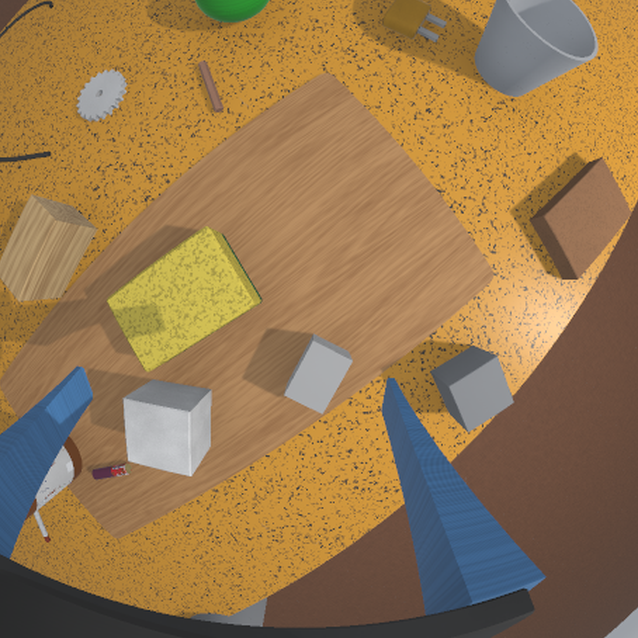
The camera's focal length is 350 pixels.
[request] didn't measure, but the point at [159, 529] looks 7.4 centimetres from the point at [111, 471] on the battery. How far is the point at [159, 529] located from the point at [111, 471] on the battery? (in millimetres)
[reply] About 78mm apart.
